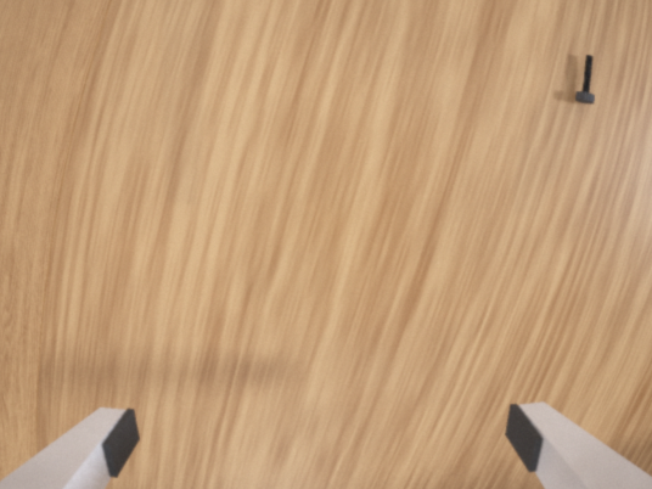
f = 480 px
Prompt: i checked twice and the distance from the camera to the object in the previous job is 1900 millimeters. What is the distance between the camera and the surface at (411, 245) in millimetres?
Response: Approximately 164 millimeters.

